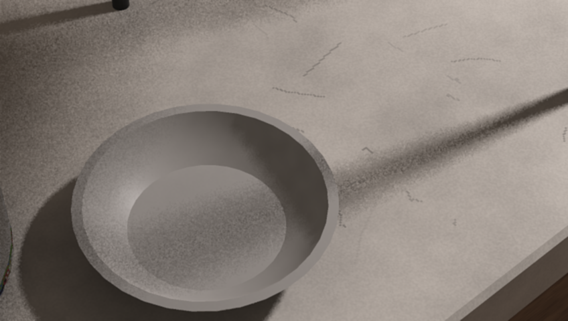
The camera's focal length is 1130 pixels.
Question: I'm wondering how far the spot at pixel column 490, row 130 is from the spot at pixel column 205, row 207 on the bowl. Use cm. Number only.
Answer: 9.6

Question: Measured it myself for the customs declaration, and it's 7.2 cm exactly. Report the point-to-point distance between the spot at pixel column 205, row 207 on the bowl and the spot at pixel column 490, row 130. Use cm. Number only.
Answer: 7.2

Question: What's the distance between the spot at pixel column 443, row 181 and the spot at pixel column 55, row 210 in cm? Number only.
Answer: 8.7

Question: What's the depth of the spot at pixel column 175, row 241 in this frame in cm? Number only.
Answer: 24.2

